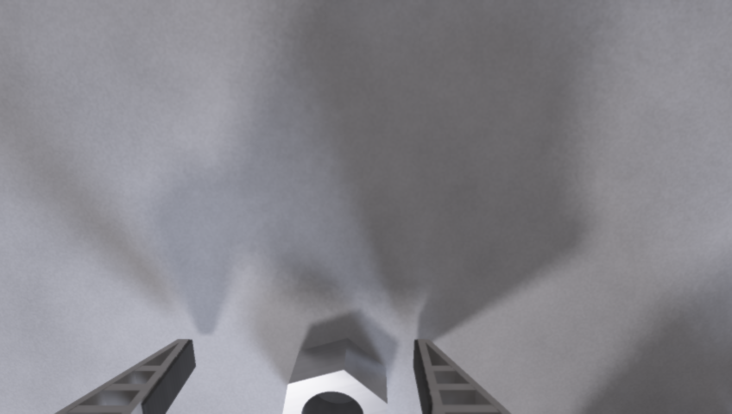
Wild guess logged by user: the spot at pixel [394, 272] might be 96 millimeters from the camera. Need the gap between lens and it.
98 millimeters.
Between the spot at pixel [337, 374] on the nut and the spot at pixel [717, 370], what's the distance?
108 millimeters.
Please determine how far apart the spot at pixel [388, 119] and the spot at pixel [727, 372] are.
119 millimeters.
